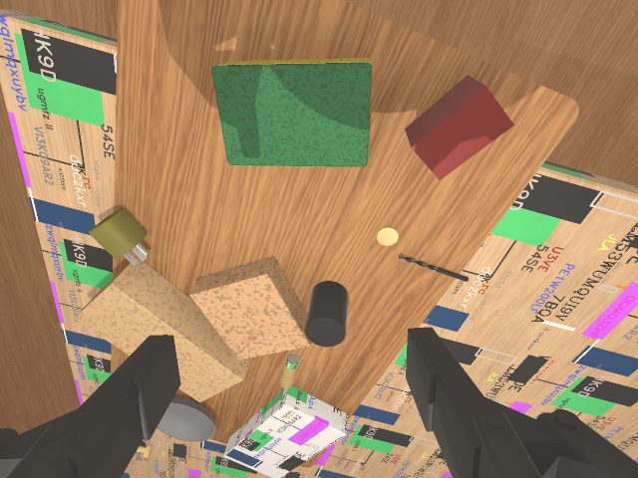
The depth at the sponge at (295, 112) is 0.239 meters.
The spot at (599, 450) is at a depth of 0.067 meters.
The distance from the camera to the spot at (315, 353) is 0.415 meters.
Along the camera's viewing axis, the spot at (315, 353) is 0.415 meters out.
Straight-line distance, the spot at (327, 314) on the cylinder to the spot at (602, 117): 0.904 meters.
